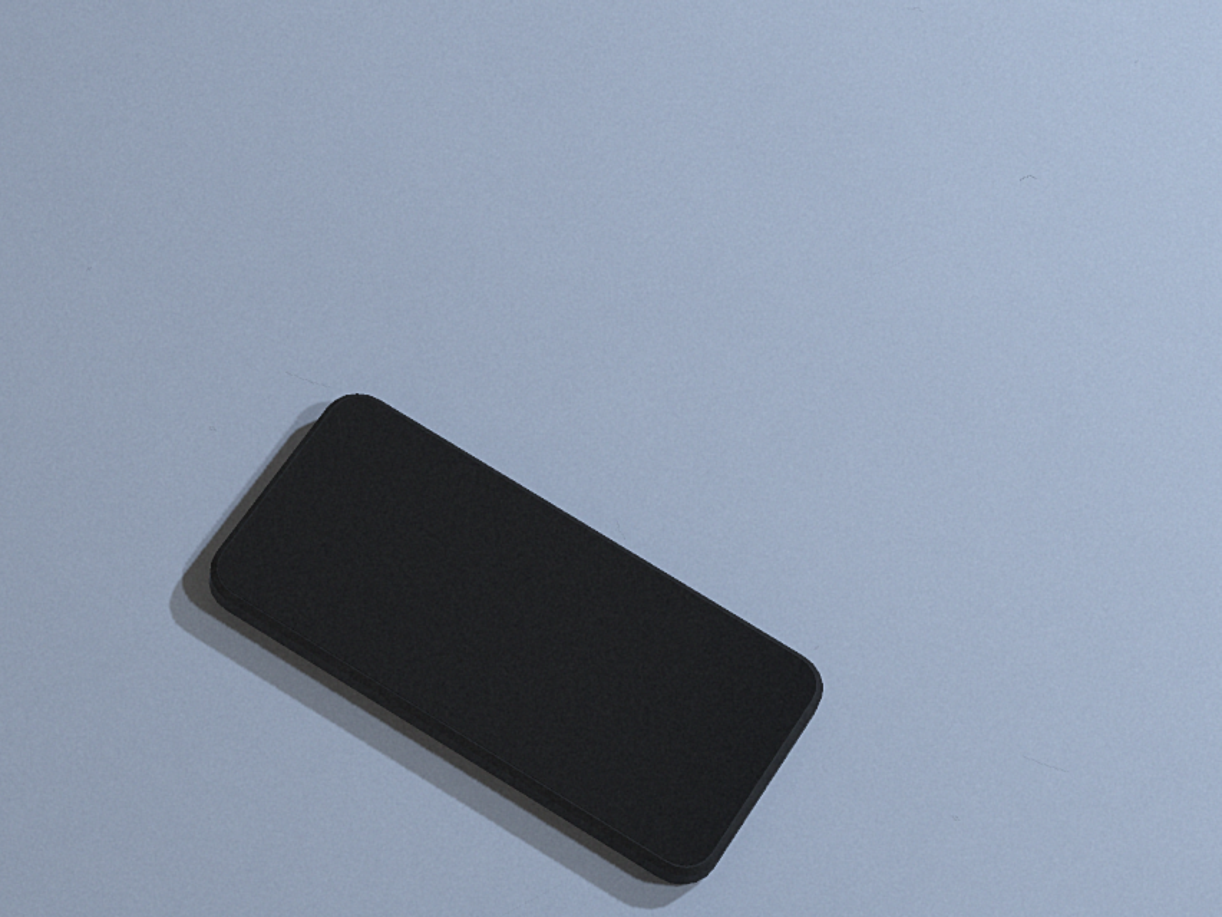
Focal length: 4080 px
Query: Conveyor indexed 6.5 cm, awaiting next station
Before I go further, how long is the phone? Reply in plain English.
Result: It's about 14.1 cm long.
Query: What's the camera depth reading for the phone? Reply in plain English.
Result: About 97.9 cm from the camera.
